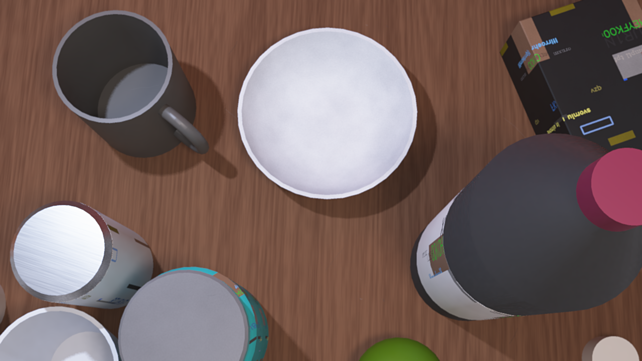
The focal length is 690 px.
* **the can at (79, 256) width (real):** 0.064 m
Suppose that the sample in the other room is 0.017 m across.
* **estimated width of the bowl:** 0.142 m
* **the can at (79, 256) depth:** 0.445 m
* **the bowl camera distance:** 0.589 m
